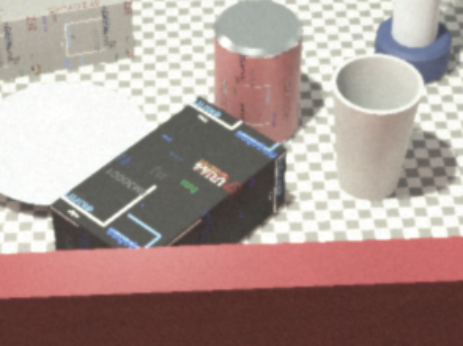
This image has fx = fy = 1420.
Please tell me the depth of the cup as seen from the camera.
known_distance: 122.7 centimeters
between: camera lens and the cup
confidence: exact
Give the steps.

Distance from the camera ~ 122.7 cm (from the question)
Answer: 122.7 cm
